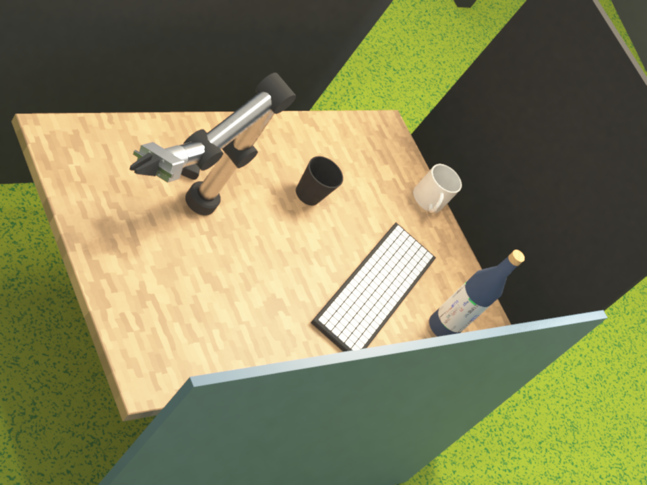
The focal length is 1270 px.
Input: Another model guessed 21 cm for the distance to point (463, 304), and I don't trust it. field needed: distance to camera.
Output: 284 cm
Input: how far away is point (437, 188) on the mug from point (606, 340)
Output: 137 cm
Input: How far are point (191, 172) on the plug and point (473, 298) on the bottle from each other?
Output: 68 cm
